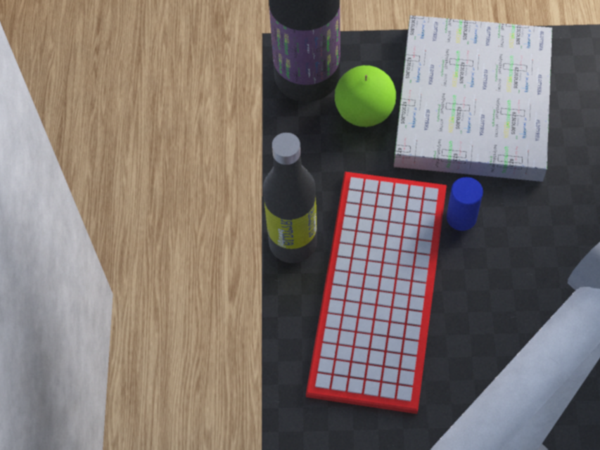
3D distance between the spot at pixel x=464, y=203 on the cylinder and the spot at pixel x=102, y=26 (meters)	1.542
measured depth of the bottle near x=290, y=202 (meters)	1.305
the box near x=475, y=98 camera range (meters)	1.501
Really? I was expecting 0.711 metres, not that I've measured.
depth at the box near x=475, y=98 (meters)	1.501
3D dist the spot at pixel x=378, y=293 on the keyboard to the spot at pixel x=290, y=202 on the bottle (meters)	0.177
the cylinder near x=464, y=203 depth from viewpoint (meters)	1.388
